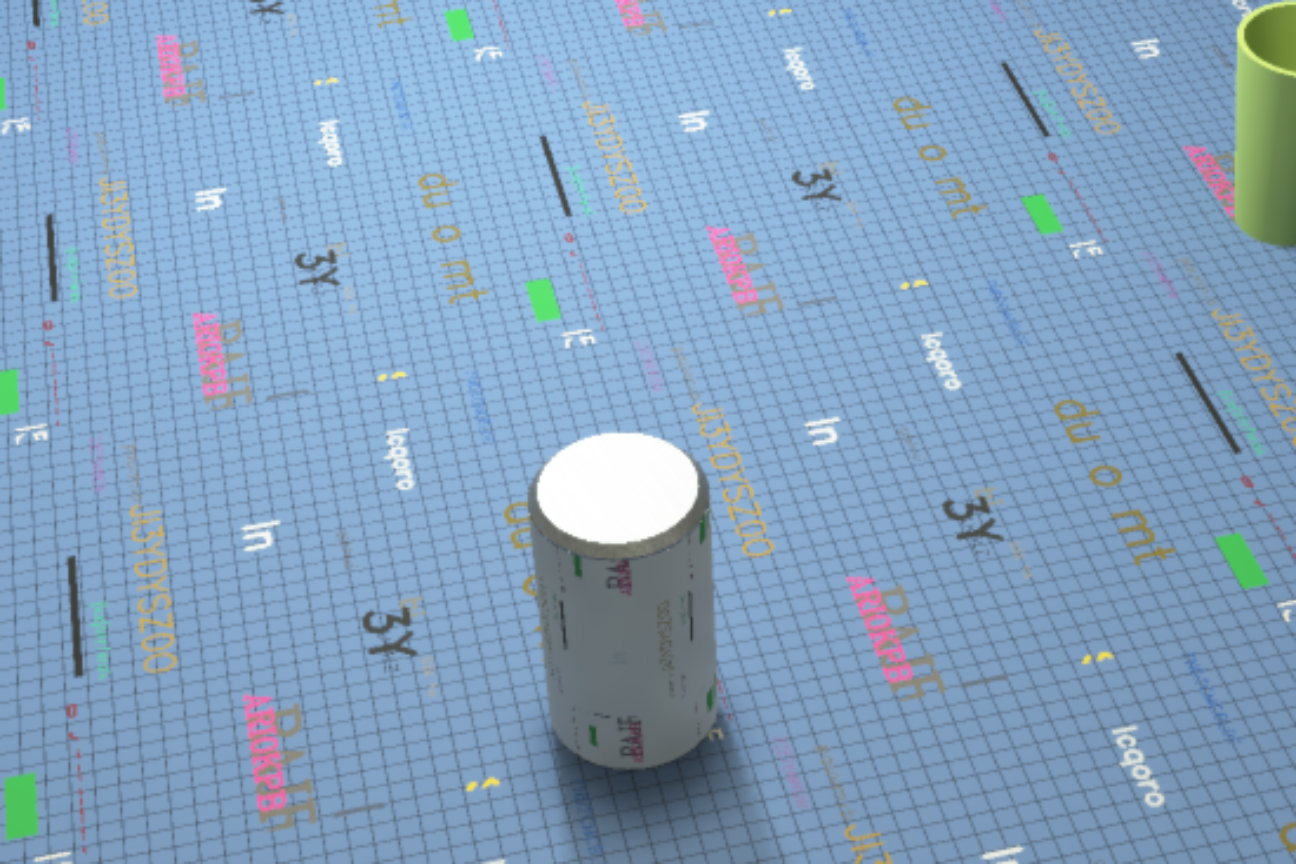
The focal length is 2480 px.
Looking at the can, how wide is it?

Something like 2.5 inches.

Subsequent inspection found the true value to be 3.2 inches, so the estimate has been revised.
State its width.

It's 3.2 inches, as stated.

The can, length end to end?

6.6 inches.

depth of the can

Depth: 44.4 inches.

